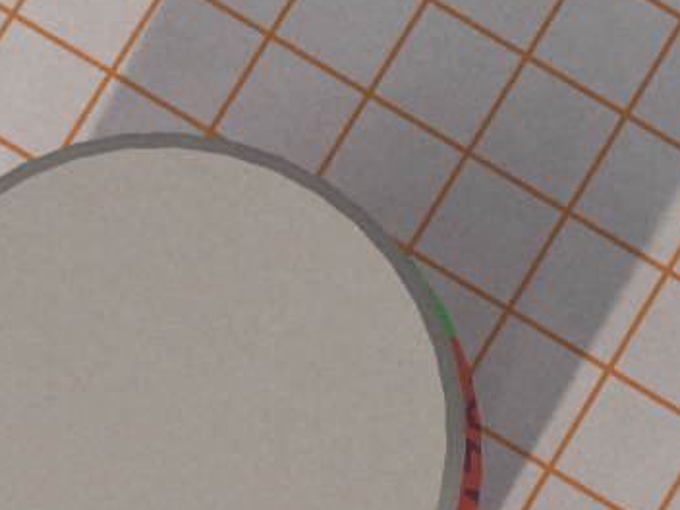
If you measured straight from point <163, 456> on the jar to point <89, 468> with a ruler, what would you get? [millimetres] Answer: 7 millimetres
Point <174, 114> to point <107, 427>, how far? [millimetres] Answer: 115 millimetres
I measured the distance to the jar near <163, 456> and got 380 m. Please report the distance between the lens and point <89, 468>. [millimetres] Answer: 381 millimetres
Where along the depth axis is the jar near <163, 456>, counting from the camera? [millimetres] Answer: Roughly 381 millimetres. The 380 m figure must have the wrong number or unit.
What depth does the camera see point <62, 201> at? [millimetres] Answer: 385 millimetres
